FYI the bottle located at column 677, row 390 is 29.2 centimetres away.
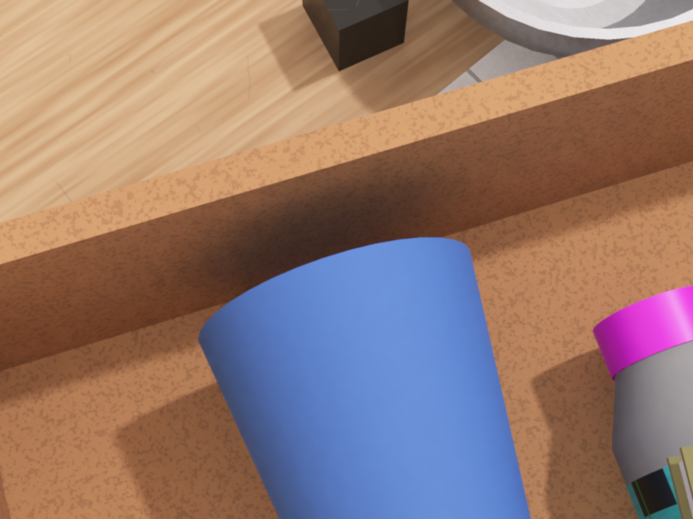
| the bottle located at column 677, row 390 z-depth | 29.2 centimetres |
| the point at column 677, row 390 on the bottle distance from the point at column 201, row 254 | 11.7 centimetres |
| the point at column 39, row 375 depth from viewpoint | 33.1 centimetres |
